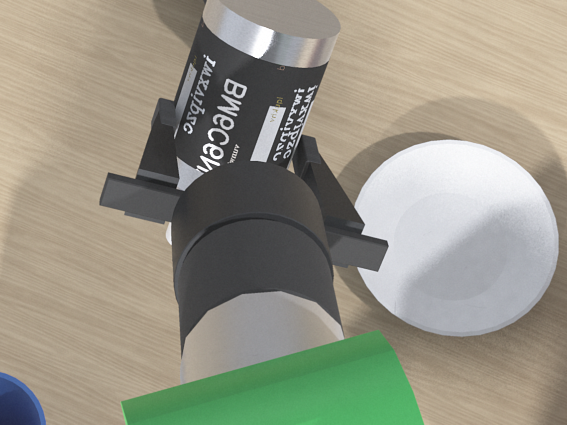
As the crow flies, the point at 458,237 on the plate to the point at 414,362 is 9.3 cm.
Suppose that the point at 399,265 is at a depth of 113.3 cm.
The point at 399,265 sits 113.3 cm from the camera.
